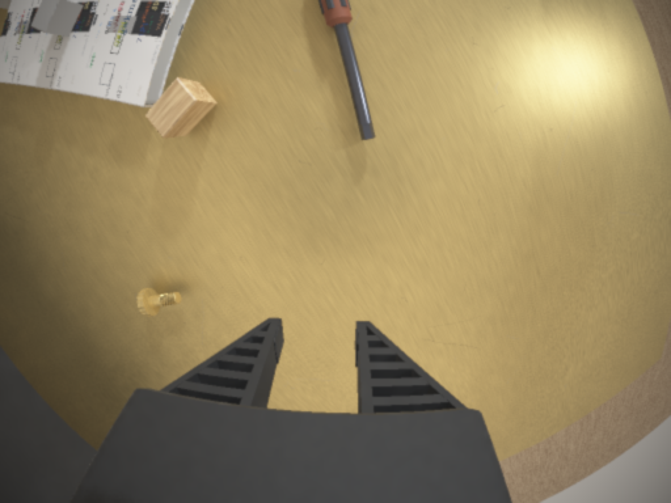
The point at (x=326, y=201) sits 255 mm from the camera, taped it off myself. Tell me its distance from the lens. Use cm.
25.5 centimeters.
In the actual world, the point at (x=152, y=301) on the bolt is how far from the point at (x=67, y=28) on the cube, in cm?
~29.8 centimeters.
